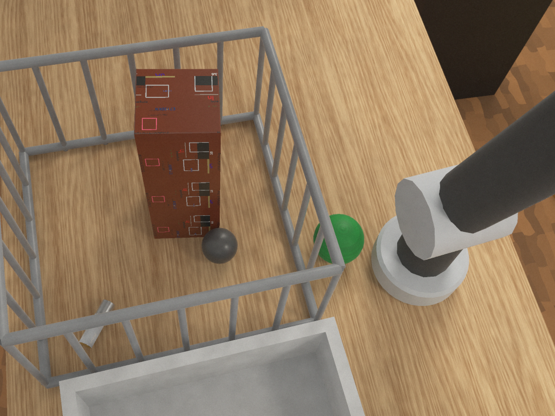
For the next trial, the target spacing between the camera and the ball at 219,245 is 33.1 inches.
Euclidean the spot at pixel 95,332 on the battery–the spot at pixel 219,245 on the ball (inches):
6.1
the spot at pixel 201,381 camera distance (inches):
26.1
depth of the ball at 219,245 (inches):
27.4
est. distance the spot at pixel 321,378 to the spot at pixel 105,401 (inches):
8.6
